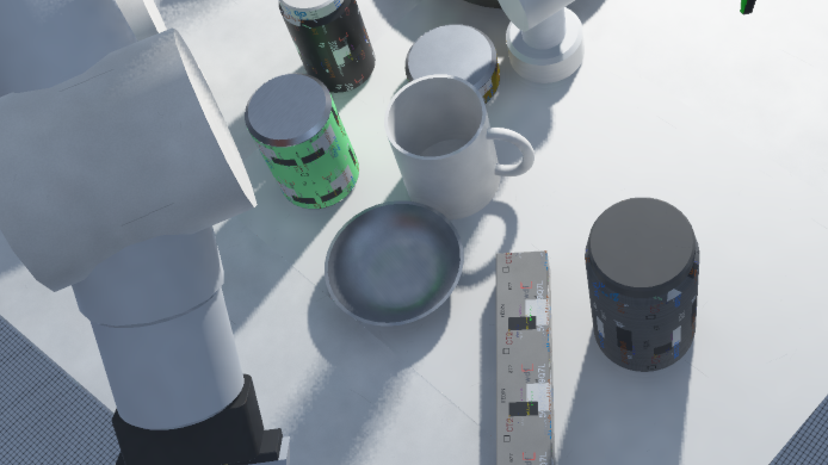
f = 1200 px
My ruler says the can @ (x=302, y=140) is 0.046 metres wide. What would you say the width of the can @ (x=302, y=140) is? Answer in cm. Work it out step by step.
True size ≈ 4.6 cm (given)
No estimate is needed, so the answer is 4.6 cm.
